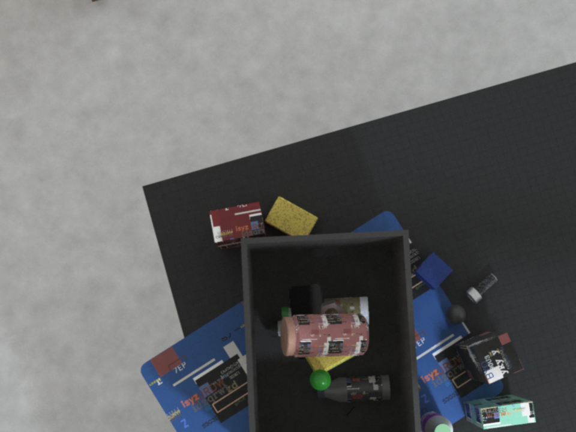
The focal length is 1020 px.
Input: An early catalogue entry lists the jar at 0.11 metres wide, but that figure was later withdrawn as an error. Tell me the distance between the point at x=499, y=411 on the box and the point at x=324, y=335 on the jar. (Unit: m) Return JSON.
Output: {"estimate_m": 0.35}
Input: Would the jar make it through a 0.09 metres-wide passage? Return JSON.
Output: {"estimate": true}
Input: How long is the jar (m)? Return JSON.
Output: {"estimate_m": 0.16}
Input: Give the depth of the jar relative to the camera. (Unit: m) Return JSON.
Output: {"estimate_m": 1.8}
